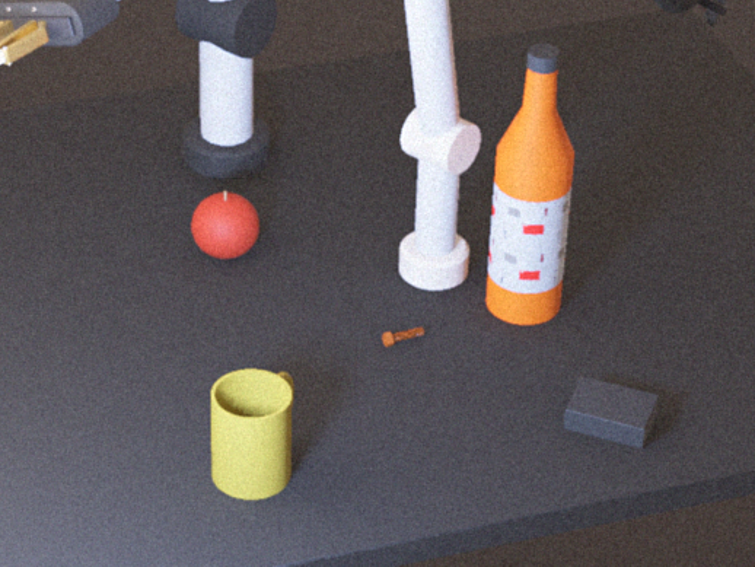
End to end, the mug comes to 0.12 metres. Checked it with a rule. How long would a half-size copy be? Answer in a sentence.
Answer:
That comes to 0.06 metres.
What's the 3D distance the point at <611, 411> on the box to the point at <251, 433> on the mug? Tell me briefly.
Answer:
0.37 metres
